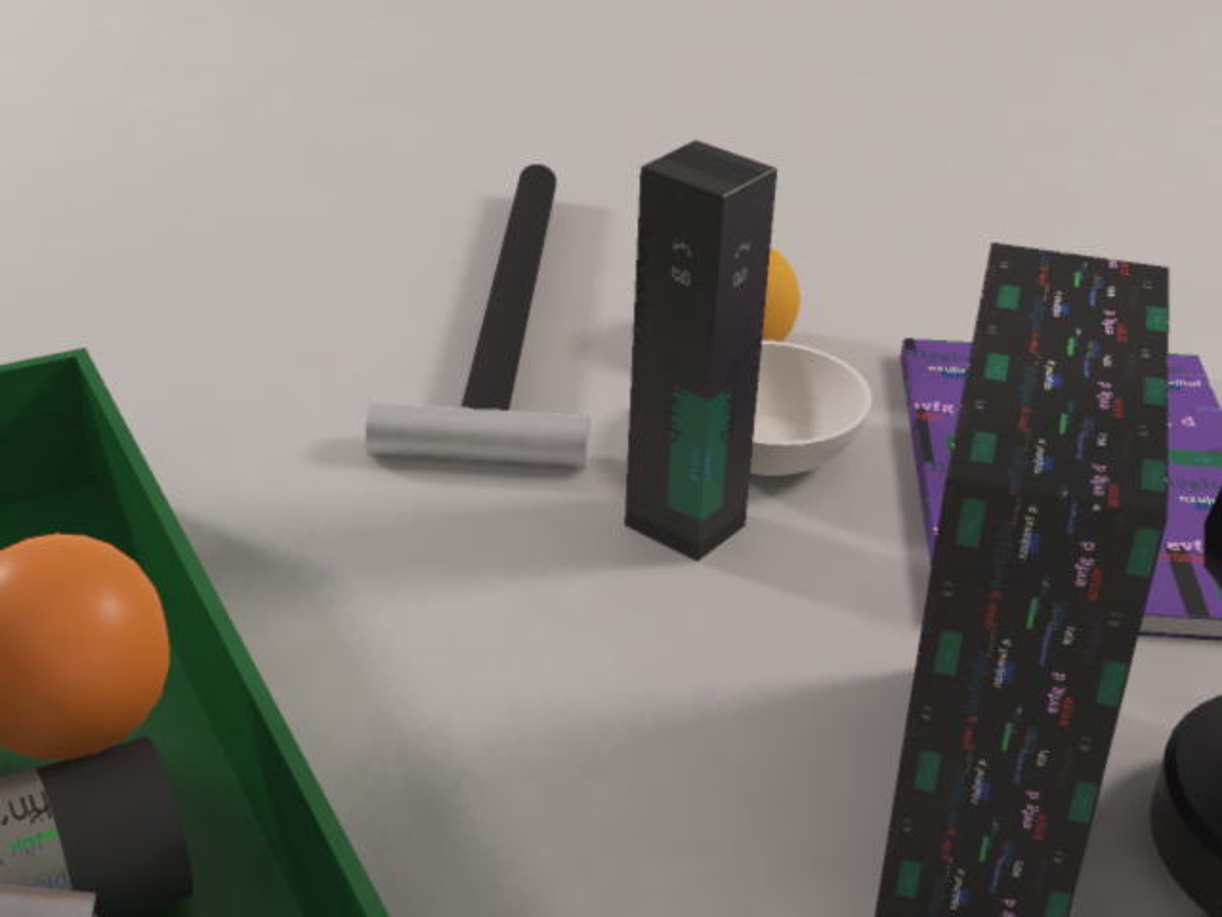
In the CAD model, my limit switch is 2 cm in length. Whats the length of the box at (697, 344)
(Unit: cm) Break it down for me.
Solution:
Depth ≈ 81.2 cm
Endpoints: (675, 549), (711, 145)
Size in pixels = √((711 - 675)² + (549 - 145)²) = 406 px
Focal length ≈ 1800 px
True size = depth · size in pixels / focal length = 81.2 · 406 / 1800 = 18.3 cm
